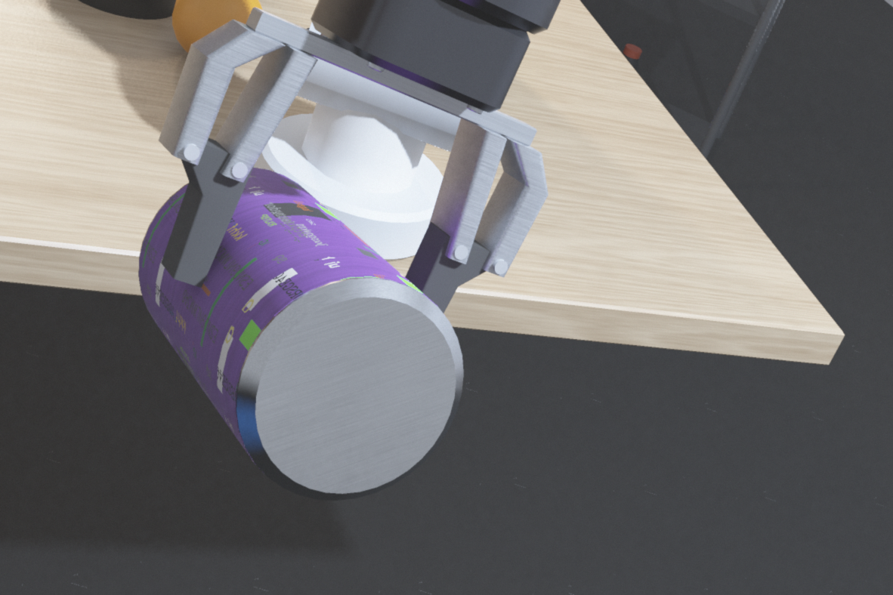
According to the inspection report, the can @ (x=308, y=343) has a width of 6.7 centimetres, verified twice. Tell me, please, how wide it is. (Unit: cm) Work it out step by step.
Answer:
Real size ~ 6.7 cm (as stated)
There's nothing to calculate: the width is 6.7 cm.
